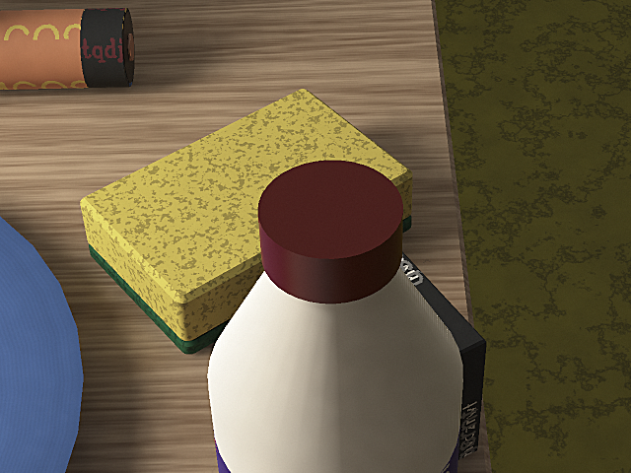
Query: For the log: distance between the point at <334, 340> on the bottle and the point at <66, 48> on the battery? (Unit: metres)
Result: 0.313 meters.
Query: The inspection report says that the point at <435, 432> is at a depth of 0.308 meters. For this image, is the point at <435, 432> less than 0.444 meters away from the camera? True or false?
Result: True.
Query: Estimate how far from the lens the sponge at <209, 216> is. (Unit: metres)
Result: 0.491 meters.
